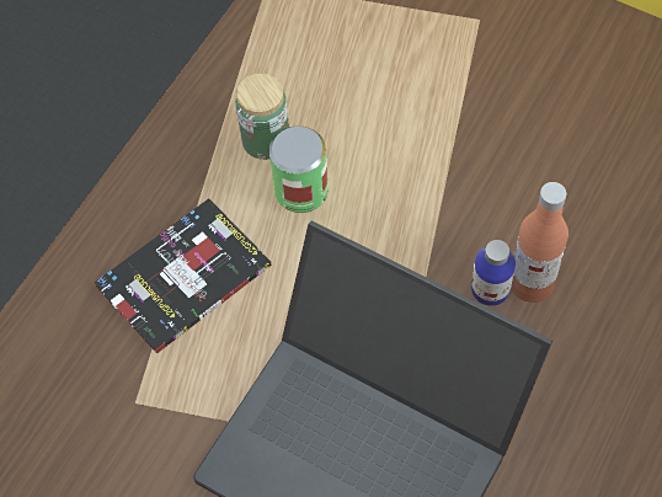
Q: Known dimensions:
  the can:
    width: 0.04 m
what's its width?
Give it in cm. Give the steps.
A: Real span = 4.0 cm, as given
There's nothing to calculate: the width is 4.0 cm.
